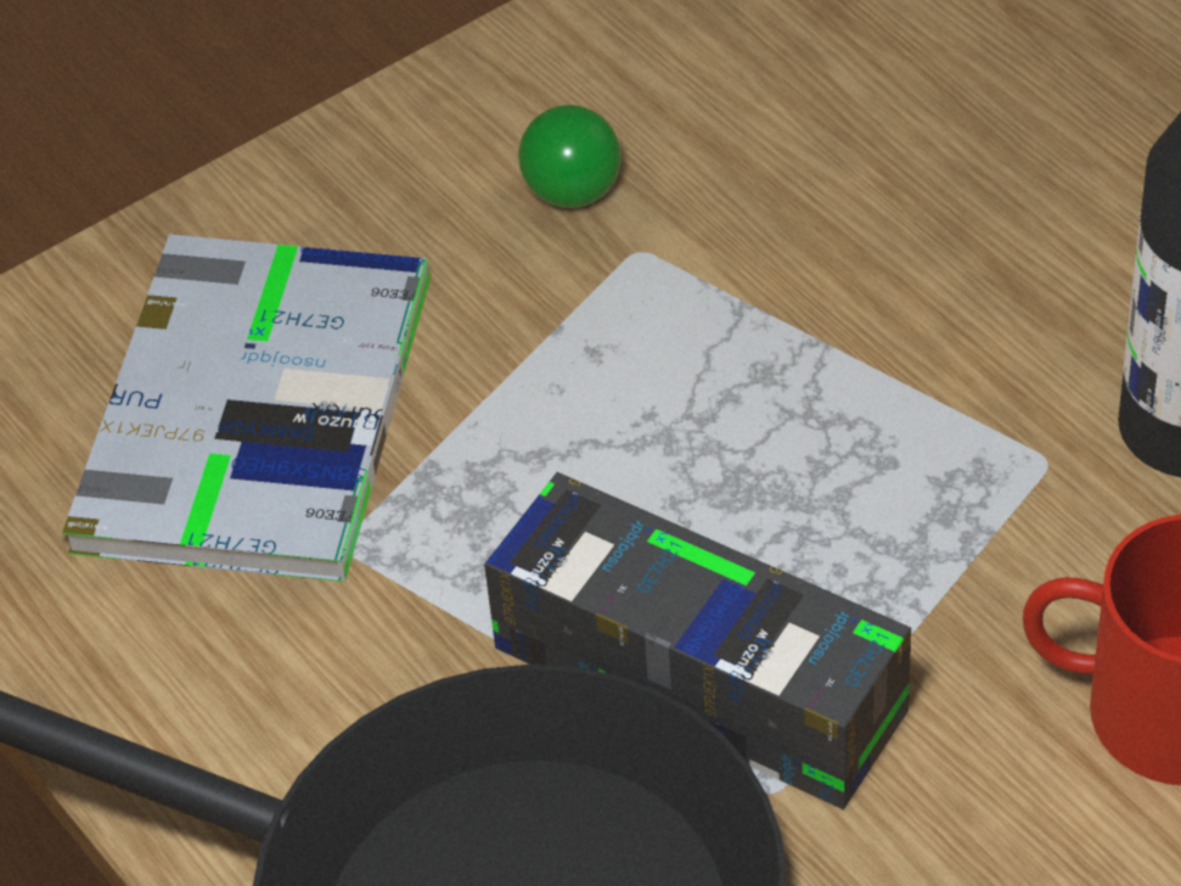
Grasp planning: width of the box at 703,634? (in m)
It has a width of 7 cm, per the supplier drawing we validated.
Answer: 0.07 m
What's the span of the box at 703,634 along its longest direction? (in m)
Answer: About 0.19 m
